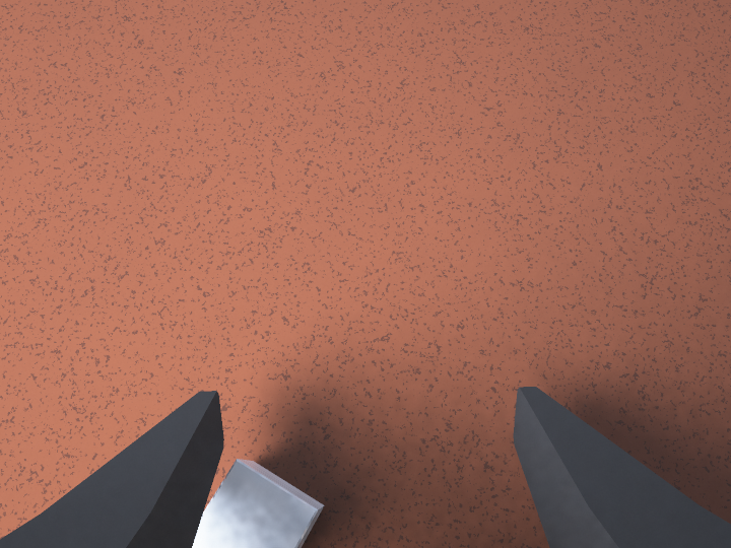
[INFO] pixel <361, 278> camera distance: 6.4 inches
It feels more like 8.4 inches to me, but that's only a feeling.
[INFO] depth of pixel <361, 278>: 6.4 inches
